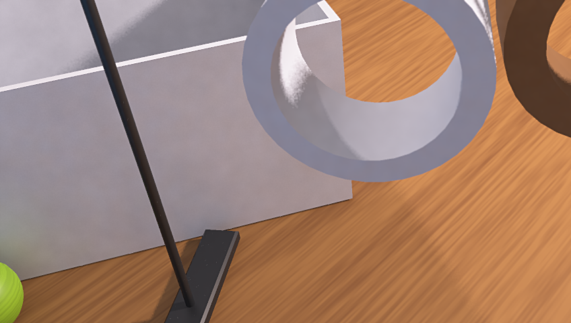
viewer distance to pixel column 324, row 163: 26 centimeters
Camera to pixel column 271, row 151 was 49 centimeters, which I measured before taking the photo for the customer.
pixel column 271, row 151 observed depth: 49 centimeters
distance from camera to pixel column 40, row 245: 49 centimeters
